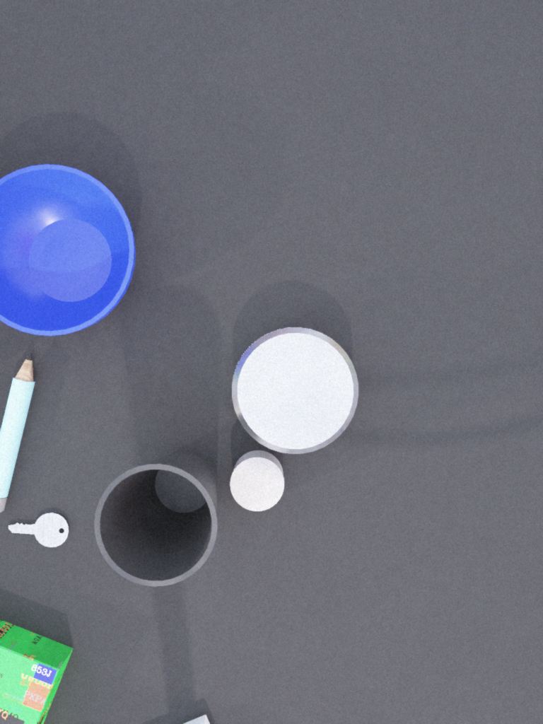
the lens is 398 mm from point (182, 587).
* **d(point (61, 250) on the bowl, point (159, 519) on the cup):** 202 mm
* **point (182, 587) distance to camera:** 398 mm
